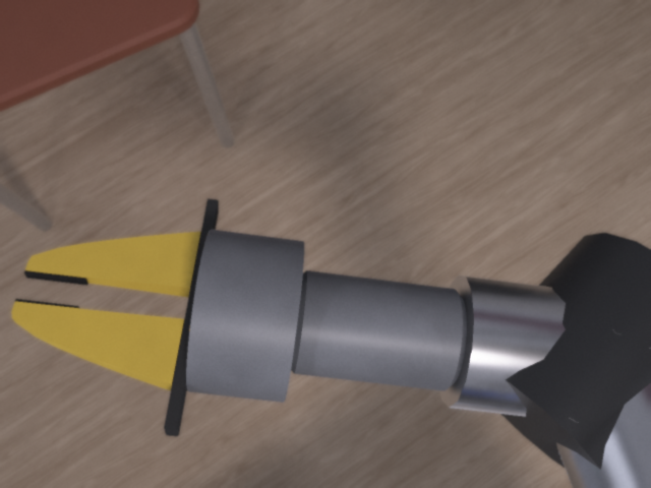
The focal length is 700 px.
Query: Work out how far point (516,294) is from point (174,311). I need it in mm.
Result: 1040 mm
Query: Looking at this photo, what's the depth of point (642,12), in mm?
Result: 1443 mm
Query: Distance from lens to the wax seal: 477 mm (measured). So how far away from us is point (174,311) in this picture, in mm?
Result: 1294 mm
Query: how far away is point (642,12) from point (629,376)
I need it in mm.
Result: 1360 mm
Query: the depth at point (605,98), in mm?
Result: 1397 mm
